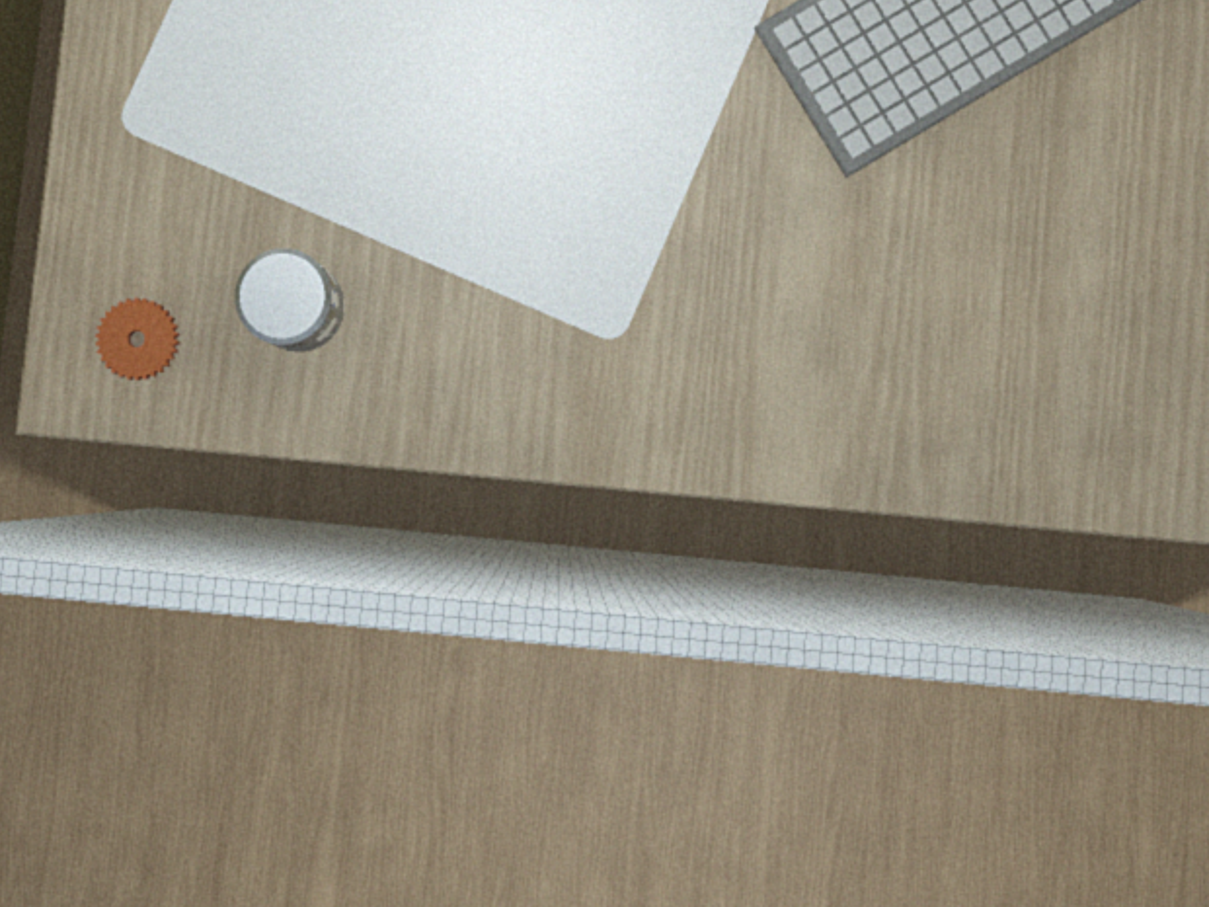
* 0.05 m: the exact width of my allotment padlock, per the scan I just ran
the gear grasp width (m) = 0.06
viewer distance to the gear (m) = 1.84
